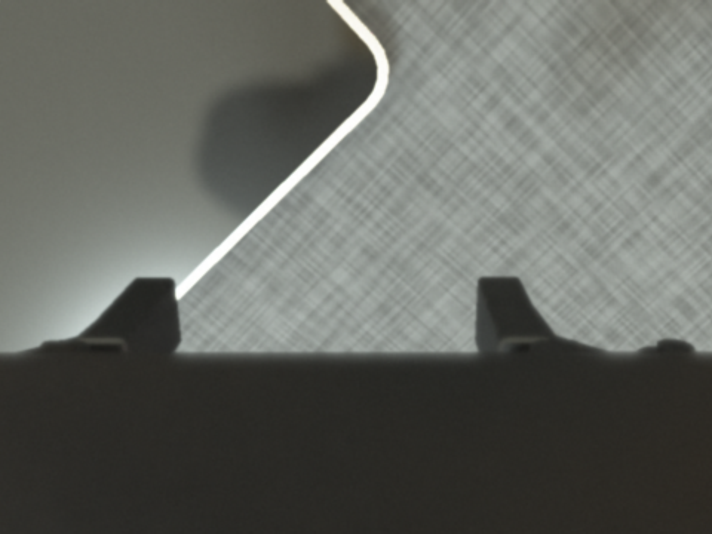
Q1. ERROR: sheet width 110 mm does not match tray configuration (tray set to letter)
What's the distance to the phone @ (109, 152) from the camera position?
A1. approx. 165 mm

